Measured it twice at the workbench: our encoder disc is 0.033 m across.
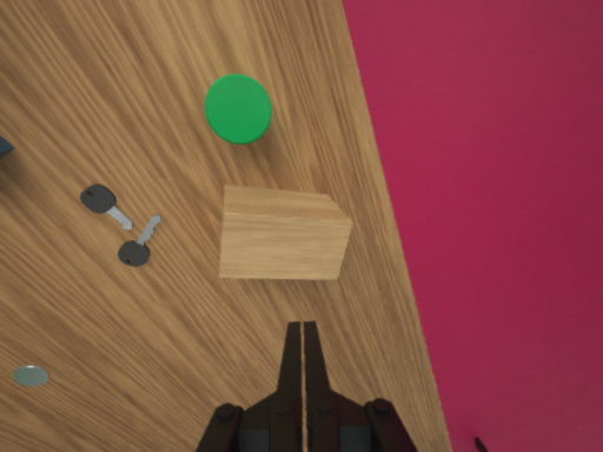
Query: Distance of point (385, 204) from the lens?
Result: Along the camera's viewing axis, point (385, 204) is 0.261 m out.
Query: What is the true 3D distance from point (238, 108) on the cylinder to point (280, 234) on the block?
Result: Going straight from point (238, 108) on the cylinder to point (280, 234) on the block covers 0.079 m.
